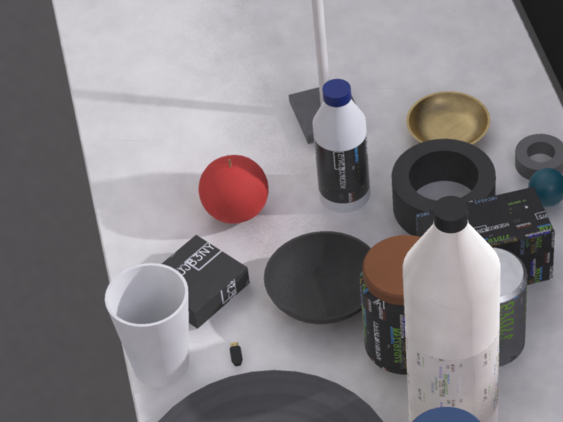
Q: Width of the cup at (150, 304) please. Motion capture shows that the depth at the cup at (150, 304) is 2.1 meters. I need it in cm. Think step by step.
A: Distance from the camera: about 210.0 cm (given)
Edge pixels: (114, 326), (188, 324)
Size in pixels = sqrt((188 - 114)^2 + (326 - 324)^2) = 74 px
Focal length: about 1780 px
True size = distance from the camera * size in pixels / focal length = 210.0 * 74 / 1780 = 8.7 cm
